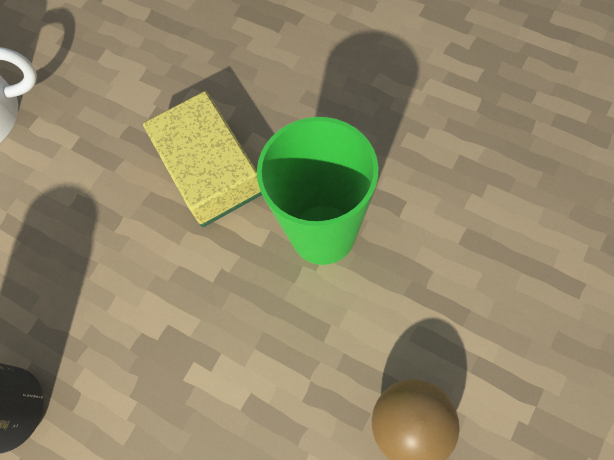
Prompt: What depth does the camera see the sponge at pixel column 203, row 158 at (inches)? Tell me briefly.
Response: Looks like 17 inches.

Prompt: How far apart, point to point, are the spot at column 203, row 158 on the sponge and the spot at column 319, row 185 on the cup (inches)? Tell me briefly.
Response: Roughly 3.7 inches in a straight line.

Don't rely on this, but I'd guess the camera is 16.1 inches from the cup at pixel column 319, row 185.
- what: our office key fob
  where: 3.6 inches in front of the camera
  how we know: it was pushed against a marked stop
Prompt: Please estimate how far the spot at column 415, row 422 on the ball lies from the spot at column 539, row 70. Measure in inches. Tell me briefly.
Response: Somewhere around 13 inches.

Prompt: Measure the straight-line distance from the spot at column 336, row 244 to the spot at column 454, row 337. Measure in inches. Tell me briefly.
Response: About 4.6 inches, straight-line.

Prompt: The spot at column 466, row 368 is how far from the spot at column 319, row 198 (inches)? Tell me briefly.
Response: 6.7 inches

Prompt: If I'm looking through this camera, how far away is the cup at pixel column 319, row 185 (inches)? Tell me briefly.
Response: Roughly 16.6 inches from the viewpoint.

